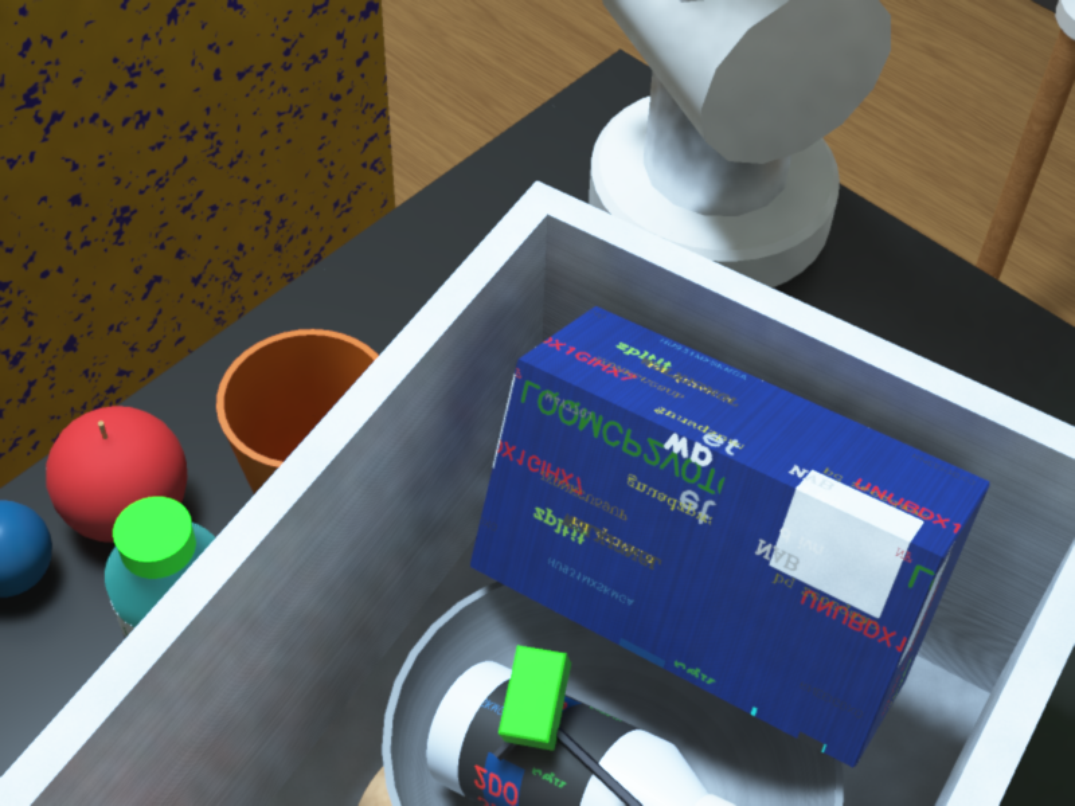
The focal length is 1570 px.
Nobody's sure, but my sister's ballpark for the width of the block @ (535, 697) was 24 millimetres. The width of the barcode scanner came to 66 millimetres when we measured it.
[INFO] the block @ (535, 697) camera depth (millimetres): 548
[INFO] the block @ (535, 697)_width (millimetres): 20
